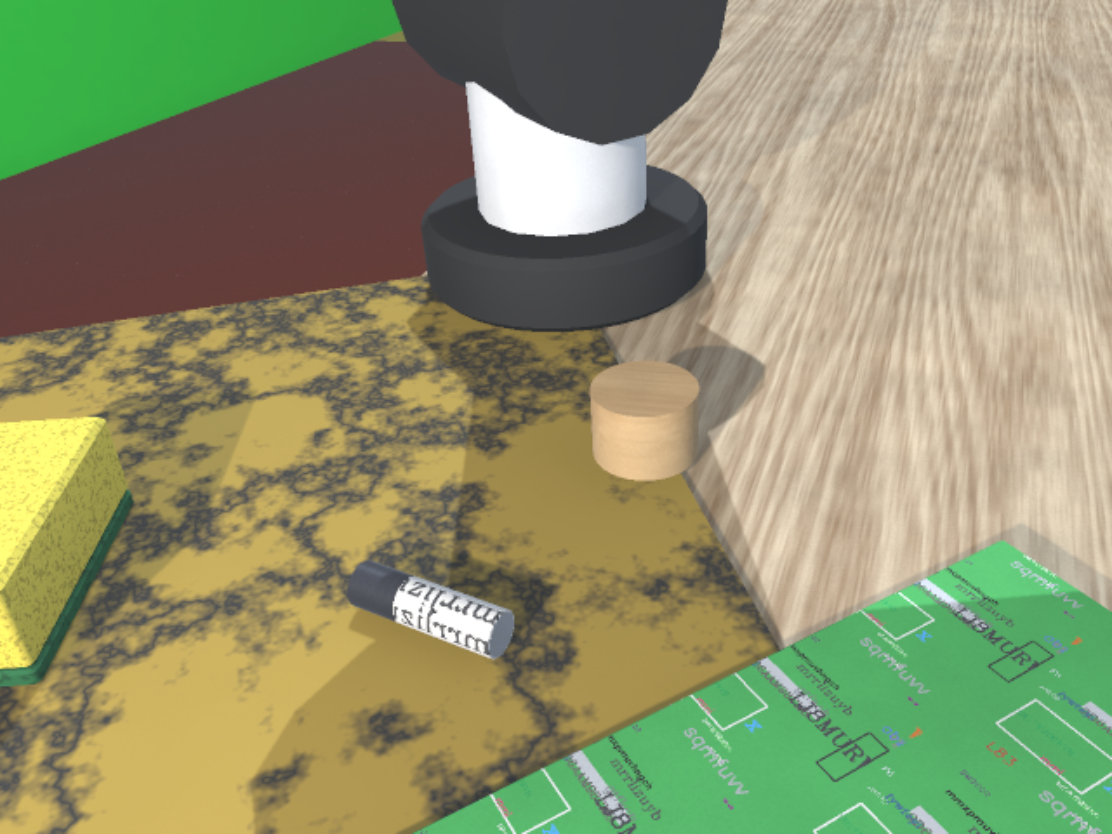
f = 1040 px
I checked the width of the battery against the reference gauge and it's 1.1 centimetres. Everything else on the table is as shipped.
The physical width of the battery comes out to 1.1 centimetres.
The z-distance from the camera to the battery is 22.9 centimetres.
